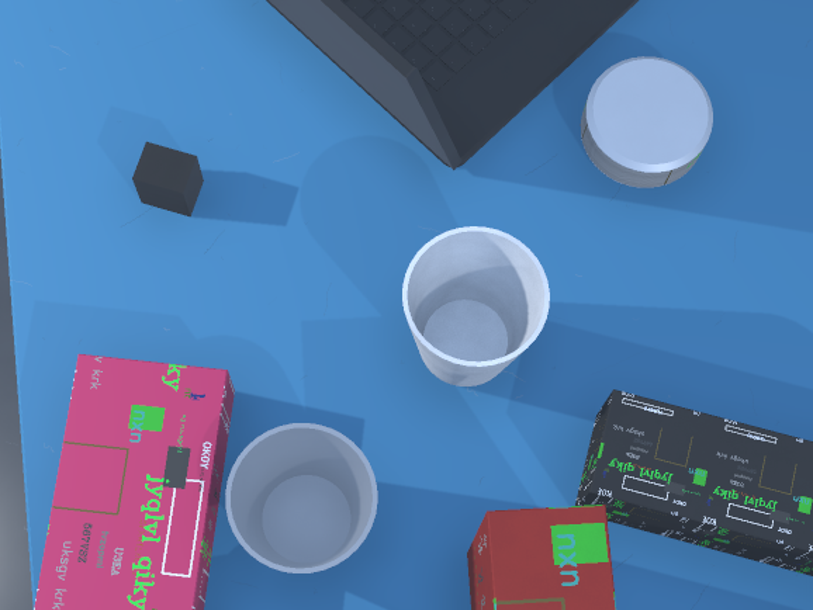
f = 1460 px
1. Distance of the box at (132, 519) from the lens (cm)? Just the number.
87.7
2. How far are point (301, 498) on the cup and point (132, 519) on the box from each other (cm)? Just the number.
11.3
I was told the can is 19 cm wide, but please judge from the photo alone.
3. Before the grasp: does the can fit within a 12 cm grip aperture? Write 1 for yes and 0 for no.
1
